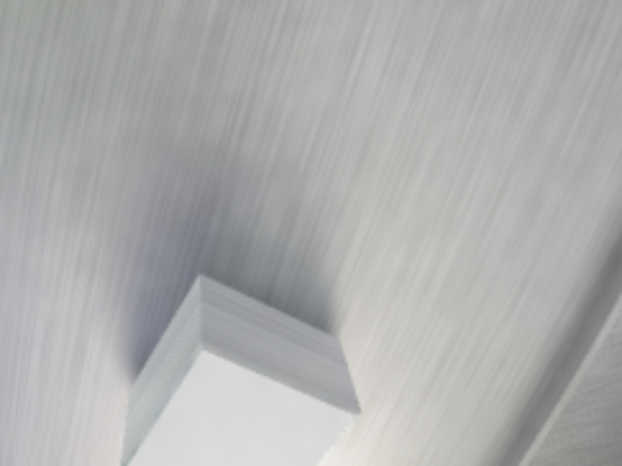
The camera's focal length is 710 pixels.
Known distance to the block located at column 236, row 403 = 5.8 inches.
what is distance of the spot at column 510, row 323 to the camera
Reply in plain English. That's 7.4 inches.
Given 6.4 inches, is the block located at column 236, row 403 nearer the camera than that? yes
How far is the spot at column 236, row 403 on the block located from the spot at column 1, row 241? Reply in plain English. I get 2.7 inches.
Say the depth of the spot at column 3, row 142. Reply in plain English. 5.8 inches from the camera.
